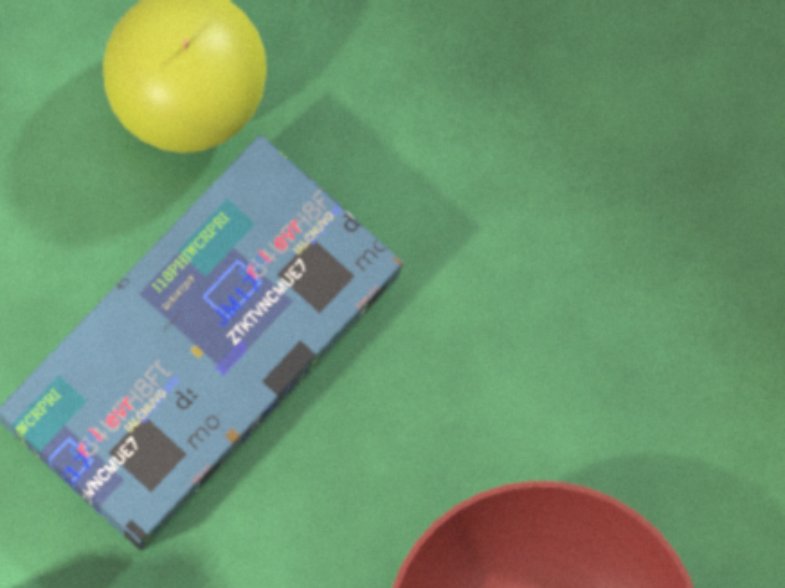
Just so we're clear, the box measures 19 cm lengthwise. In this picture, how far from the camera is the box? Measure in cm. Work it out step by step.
True span = 19.0 cm (your figure)
Opposite edges: (67, 482), (332, 200)
Span in pixels = √((332 - 67)² + (482 - 200)²) = 387 px
Focal length ≈ 2780 px
Depth = focal length × true span / span in pixels = 2780 × 19.0 / 387 = 136.5 cm
